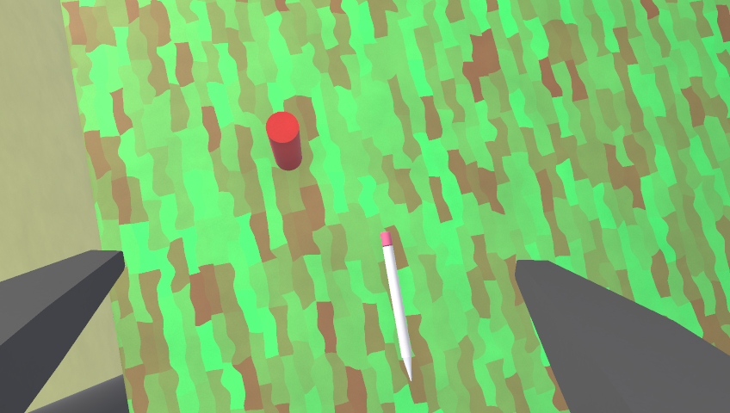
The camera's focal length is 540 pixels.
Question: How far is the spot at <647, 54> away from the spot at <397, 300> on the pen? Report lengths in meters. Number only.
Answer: 0.324

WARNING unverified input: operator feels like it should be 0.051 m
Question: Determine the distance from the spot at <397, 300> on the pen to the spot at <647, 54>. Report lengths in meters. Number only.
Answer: 0.324

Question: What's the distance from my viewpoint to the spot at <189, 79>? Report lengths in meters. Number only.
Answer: 0.454

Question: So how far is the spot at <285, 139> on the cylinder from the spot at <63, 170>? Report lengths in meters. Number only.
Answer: 0.934

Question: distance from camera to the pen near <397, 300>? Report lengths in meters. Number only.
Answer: 0.431

